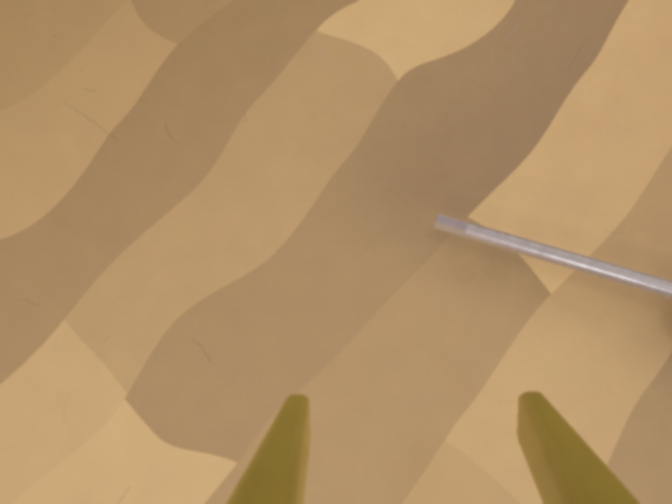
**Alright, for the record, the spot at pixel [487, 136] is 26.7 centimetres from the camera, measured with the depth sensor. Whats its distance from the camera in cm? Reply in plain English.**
In camera coordinates, the spot at pixel [487, 136] has a depth of 26.7 centimetres.

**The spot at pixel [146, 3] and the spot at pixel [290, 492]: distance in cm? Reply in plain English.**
Taking depth into account, the spot at pixel [146, 3] and the spot at pixel [290, 492] are 24 centimetres apart.

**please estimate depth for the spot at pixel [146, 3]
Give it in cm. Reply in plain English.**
The camera depth at the spot at pixel [146, 3] is 31 centimetres.

